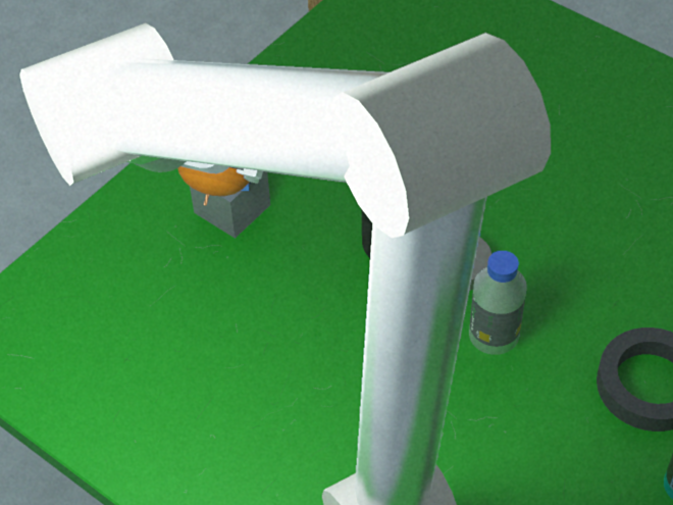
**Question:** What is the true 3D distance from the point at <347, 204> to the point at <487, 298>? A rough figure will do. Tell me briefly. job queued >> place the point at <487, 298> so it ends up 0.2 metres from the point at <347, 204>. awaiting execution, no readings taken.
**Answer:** approx 0.26 metres

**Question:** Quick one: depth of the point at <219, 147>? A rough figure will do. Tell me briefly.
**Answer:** The camera is 0.78 metres from the point at <219, 147>.

